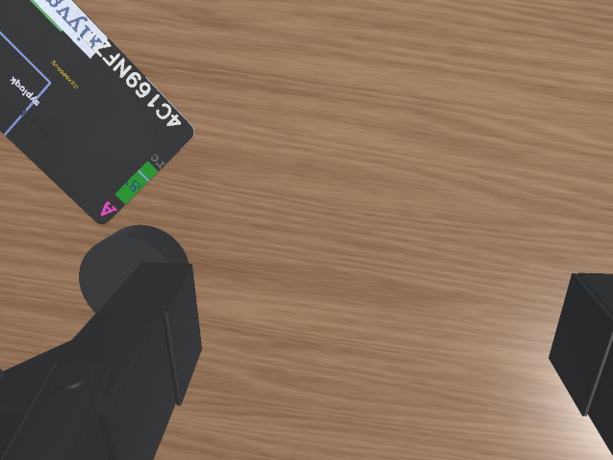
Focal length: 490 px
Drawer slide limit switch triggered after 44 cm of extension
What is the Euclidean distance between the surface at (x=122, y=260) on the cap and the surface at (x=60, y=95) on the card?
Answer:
About 6.3 cm
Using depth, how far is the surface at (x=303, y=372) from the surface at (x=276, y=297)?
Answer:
About 3.5 cm
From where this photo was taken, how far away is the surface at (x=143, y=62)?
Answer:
About 17.3 cm
